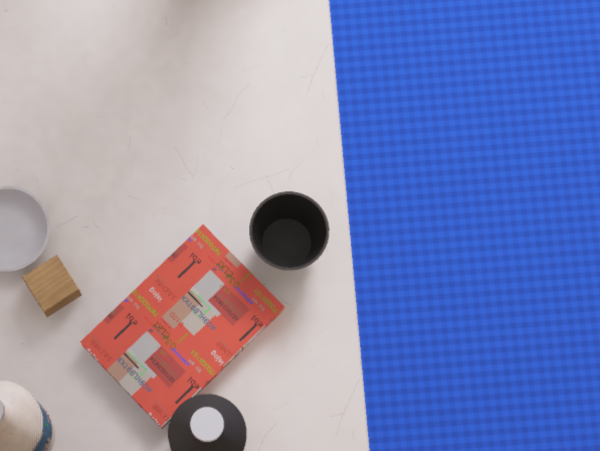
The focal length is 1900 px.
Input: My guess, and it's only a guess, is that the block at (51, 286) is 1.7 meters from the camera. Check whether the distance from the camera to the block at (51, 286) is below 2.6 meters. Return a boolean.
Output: True
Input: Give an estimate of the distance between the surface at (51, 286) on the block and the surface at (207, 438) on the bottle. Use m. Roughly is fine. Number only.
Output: 0.4
